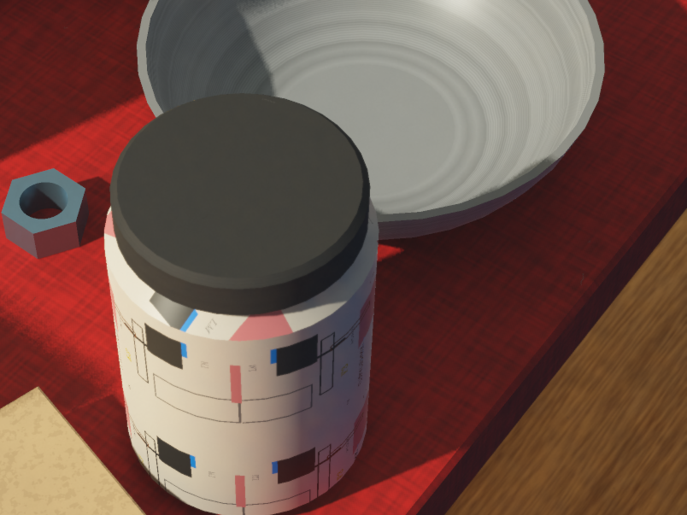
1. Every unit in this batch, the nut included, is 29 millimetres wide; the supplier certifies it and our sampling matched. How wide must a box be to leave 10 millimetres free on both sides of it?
49 millimetres
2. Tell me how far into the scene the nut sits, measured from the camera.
~615 millimetres
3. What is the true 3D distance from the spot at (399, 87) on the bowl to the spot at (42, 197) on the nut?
~138 millimetres
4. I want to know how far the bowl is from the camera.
~649 millimetres
